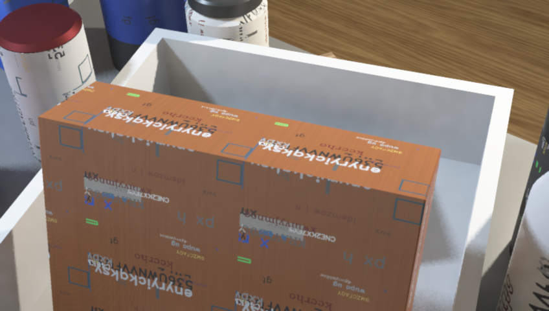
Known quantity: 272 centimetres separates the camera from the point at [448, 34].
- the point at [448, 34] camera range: 272 centimetres.
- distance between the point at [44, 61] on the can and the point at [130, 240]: 25 centimetres.
